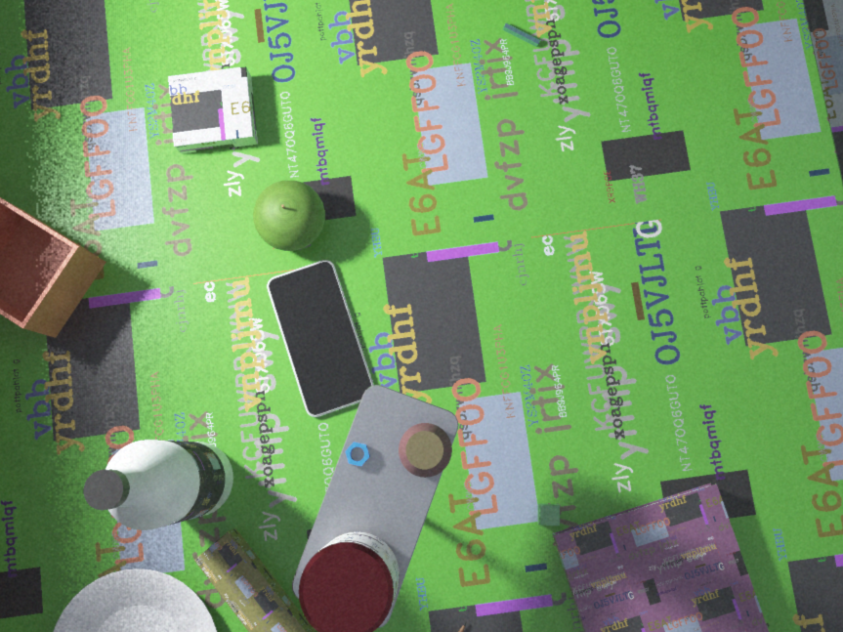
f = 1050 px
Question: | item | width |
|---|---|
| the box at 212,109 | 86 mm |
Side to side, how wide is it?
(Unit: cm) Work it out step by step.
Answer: True size ≈ 8.6 cm, as given
No estimate is needed, so the answer is 8.6 cm.
